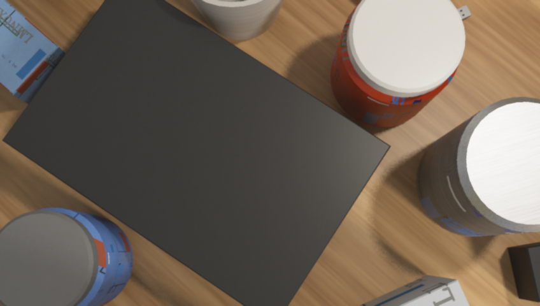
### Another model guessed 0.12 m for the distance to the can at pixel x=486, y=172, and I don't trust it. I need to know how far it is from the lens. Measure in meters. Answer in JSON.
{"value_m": 0.348}

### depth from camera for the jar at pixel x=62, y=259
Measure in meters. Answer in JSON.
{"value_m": 0.354}

